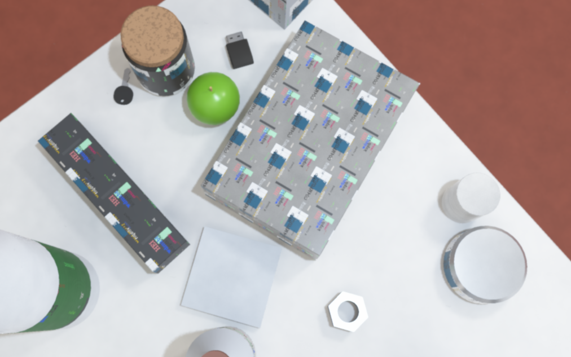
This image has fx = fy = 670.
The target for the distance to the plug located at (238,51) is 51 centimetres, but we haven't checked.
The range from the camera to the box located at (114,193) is 75 centimetres.
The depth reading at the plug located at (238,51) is 81 centimetres.
